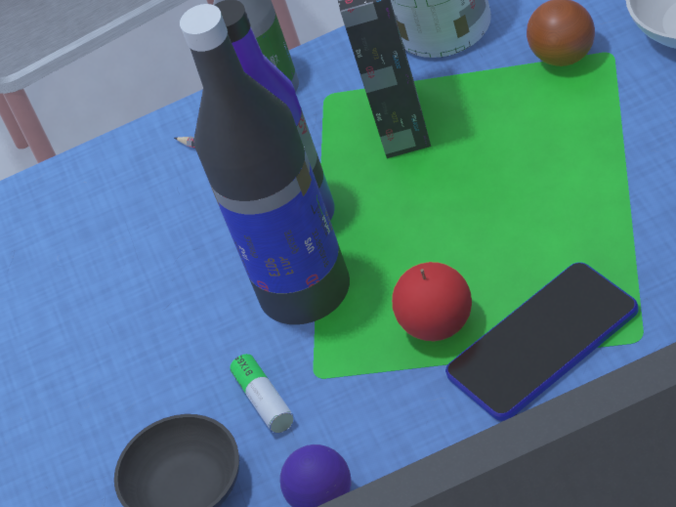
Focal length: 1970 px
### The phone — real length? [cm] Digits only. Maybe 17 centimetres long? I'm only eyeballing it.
14

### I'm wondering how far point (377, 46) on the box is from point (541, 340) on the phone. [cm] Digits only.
27

